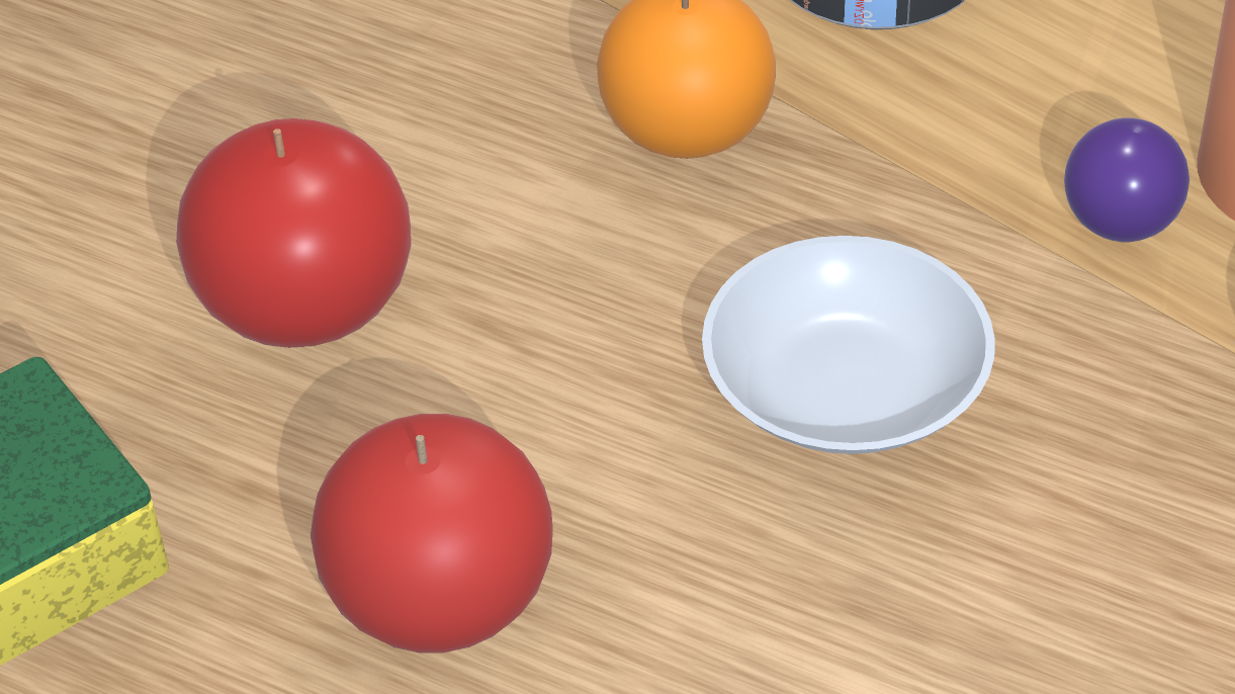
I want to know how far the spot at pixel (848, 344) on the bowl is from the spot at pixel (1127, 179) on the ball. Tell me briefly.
Around 110 millimeters.

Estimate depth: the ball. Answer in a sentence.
It's 889 millimeters away.

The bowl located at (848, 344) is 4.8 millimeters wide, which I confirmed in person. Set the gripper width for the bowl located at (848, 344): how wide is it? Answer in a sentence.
Roughly 95 millimeters. The 4.8 millimeters figure must have the wrong number or unit.

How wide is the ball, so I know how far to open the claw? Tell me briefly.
Probably around 42 millimeters.

